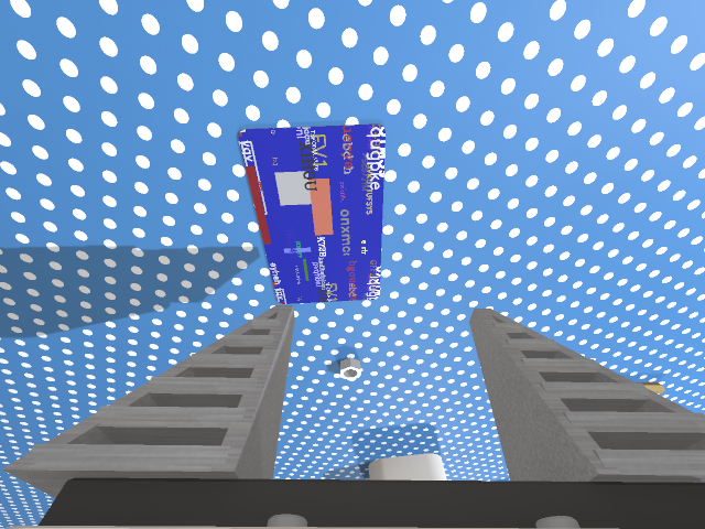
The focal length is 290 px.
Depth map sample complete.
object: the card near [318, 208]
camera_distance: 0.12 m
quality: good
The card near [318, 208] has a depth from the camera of 0.12 m.
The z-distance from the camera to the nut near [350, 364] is 0.175 m.
